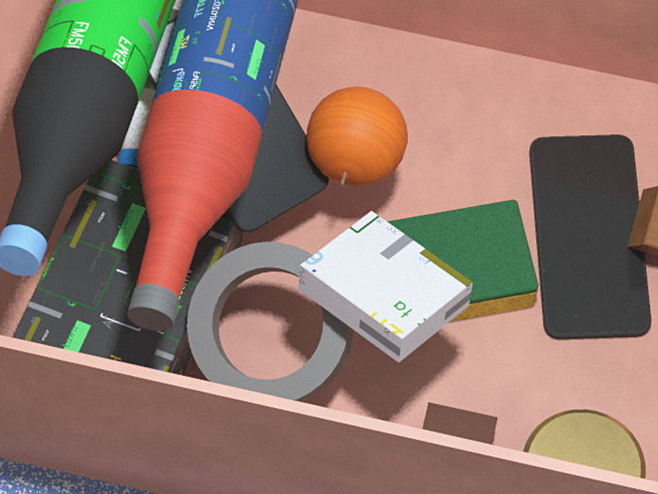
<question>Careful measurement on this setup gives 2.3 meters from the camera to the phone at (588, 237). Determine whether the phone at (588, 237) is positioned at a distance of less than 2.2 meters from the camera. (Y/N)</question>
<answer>N</answer>
